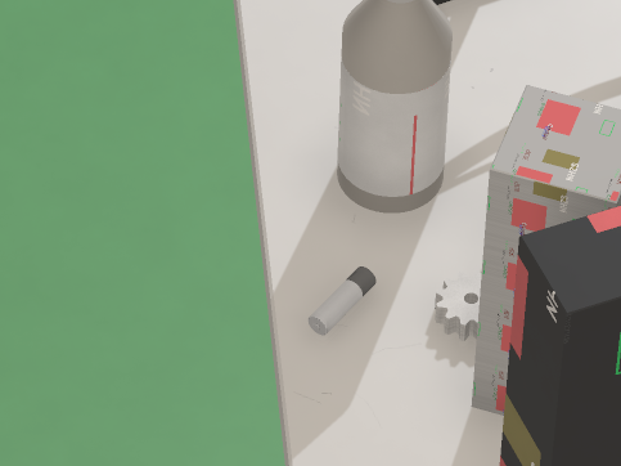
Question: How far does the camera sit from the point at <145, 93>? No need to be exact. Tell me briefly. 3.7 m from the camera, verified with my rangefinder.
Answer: Using the given value, 3.7 m.

